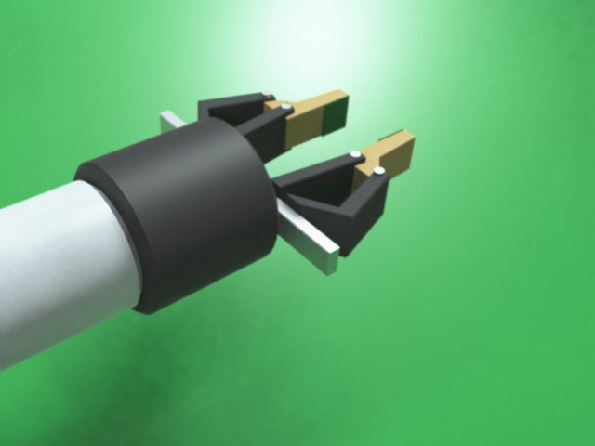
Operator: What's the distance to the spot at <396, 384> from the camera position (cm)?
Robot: Close to 41.8 centimeters.
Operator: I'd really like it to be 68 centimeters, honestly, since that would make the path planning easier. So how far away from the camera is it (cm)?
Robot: Looks like 41.8 centimeters.
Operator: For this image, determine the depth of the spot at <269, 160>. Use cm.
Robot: The camera is 37.2 centimeters from the spot at <269, 160>.
